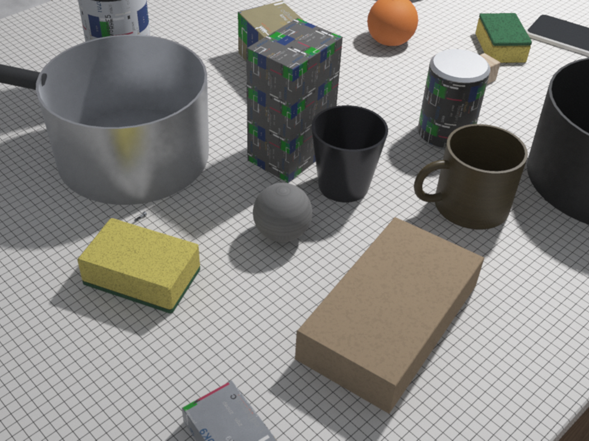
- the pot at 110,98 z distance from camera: 1002 millimetres
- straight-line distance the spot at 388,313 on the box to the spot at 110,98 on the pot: 504 millimetres
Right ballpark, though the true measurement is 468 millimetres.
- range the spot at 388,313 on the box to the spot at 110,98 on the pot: 468 millimetres
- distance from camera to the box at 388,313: 674 millimetres
